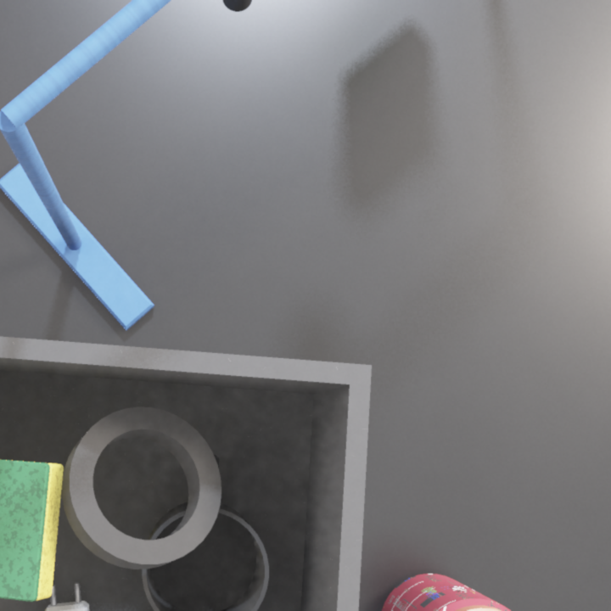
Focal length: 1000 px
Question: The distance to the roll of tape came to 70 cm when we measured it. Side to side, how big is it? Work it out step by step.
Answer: Depth = 70.0 cm (from the question)
Opposite edges: (85, 546), (198, 433)
Apparent span = √((198 − 85)² + (546 − 433)²) = 160 px
Actual span = depth × apparent span ÷ focal length = 70.0 × 160 ÷ 1000 = 11.2 cm
